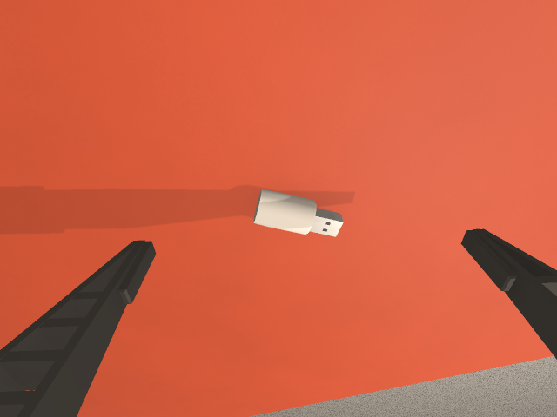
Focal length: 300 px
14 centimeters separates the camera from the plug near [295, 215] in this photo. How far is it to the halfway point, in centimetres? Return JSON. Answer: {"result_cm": 7}
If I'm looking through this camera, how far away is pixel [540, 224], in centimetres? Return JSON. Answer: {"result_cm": 15.9}
